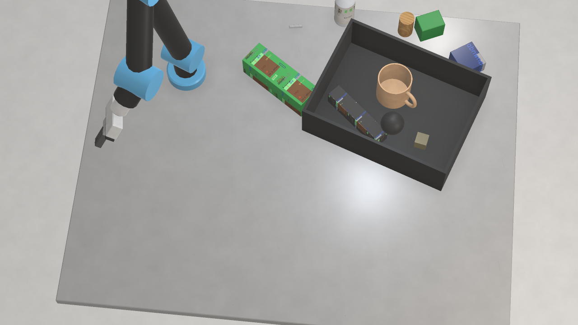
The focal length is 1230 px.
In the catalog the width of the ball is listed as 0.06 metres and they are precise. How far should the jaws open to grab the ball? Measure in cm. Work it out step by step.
Physical size = 6.0 cm (from the question)
Answer: 6.0 cm
